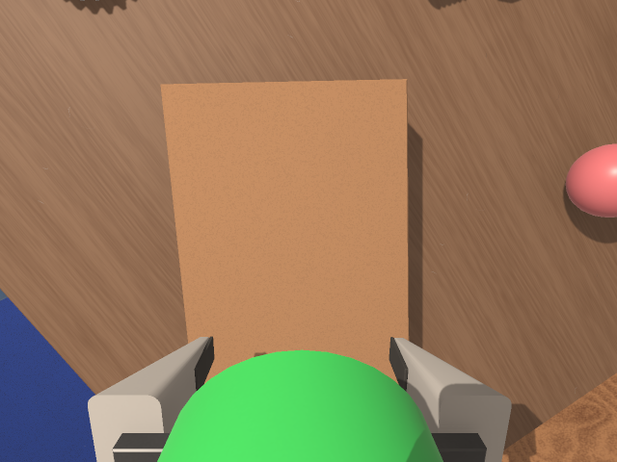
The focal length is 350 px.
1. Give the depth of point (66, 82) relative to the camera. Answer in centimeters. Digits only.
18.5
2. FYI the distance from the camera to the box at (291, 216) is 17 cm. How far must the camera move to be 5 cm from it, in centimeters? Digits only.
12
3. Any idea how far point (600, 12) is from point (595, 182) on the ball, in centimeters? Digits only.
10.8
